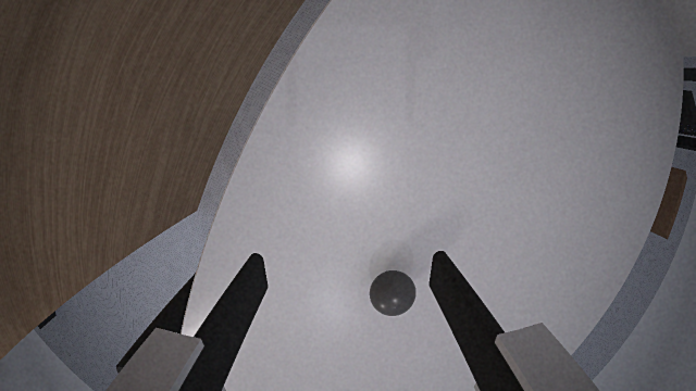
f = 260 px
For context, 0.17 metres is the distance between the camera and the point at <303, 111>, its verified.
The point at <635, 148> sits 0.18 metres from the camera.
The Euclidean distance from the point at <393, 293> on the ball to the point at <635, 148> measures 0.37 metres.
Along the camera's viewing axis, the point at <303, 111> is 0.17 metres out.
